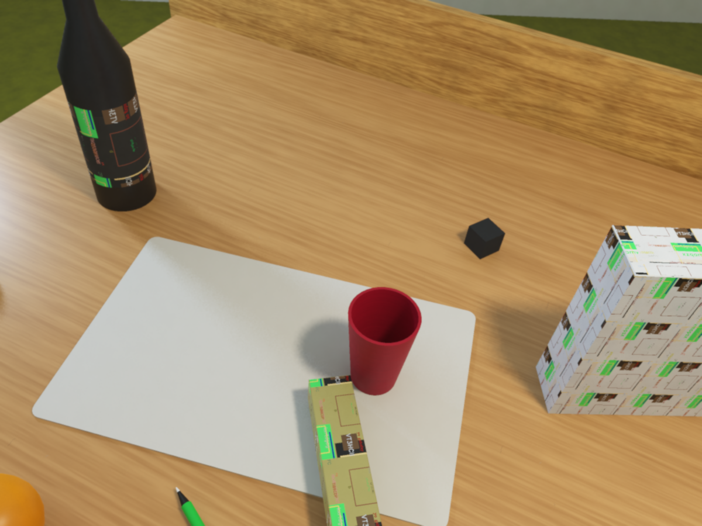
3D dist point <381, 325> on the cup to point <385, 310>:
0.022 m
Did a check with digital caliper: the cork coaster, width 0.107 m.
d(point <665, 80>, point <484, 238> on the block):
0.37 m
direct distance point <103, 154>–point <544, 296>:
0.55 m
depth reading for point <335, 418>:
0.559 m
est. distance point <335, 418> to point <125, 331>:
0.254 m
